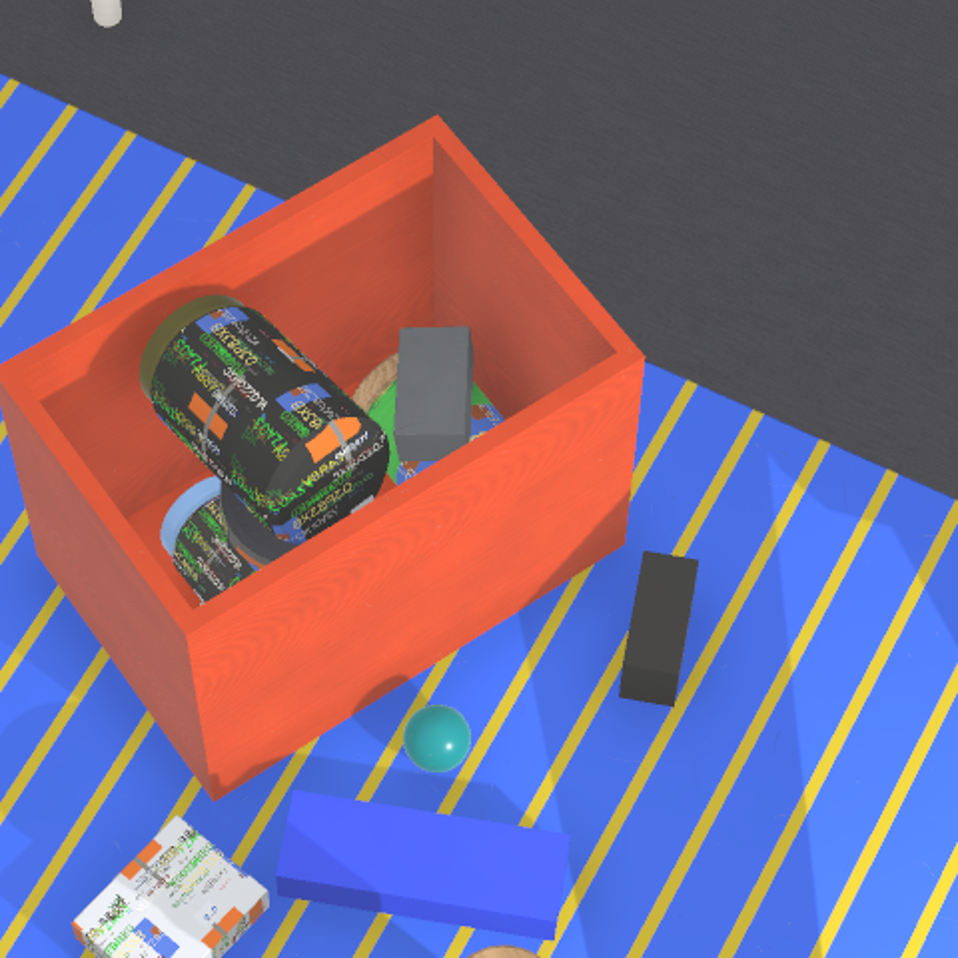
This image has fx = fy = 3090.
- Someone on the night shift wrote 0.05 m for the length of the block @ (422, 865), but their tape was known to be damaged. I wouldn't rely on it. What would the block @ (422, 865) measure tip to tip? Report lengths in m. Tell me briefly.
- 0.16 m.
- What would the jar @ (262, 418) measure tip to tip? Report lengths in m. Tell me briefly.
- Maybe 0.16 m.
